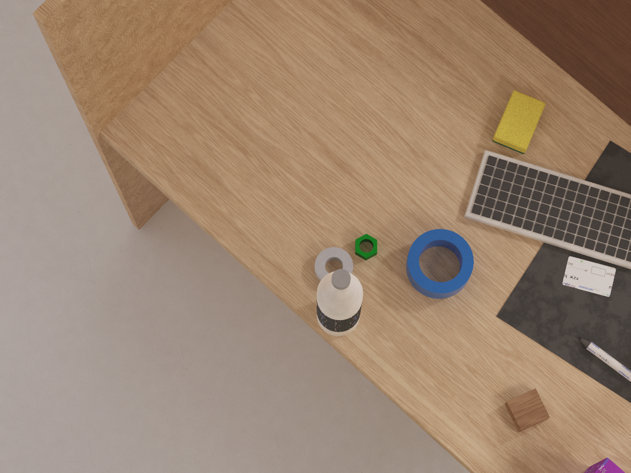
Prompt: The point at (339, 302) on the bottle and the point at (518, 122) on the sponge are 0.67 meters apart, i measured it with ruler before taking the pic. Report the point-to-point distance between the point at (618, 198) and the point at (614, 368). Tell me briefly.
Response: 0.39 meters

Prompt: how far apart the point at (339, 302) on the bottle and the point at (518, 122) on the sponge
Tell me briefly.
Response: Straight line: 0.67 meters.

